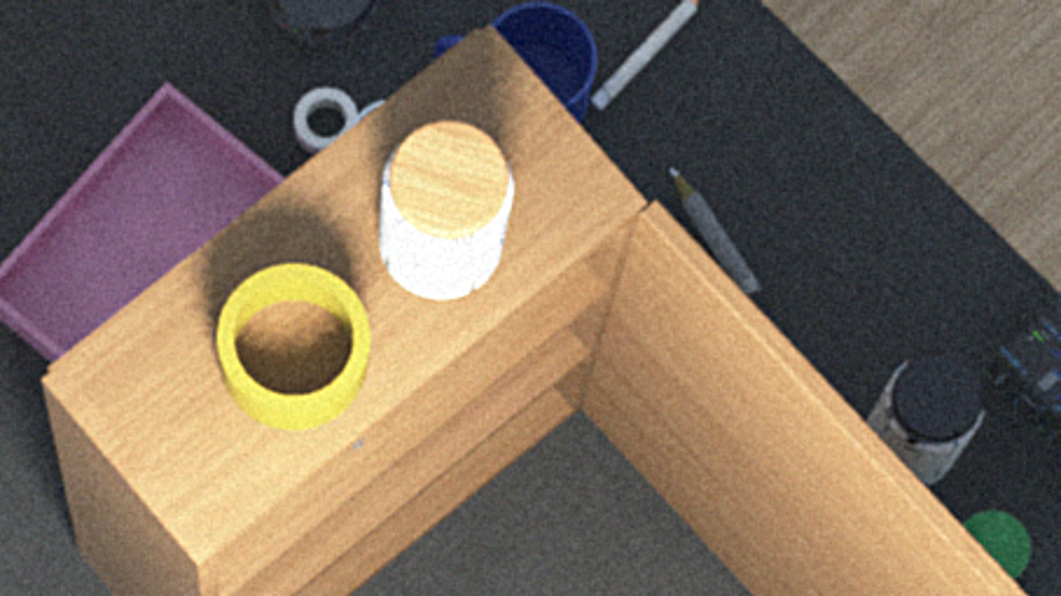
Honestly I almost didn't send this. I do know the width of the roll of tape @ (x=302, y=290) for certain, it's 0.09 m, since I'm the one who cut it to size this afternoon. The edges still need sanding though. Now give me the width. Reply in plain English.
The width across the roll of tape @ (x=302, y=290) works out to 0.09 m.
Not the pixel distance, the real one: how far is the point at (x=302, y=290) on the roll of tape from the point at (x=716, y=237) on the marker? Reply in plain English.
Measured in 3D, the distance from the point at (x=302, y=290) on the roll of tape to the point at (x=716, y=237) on the marker is 0.63 m.
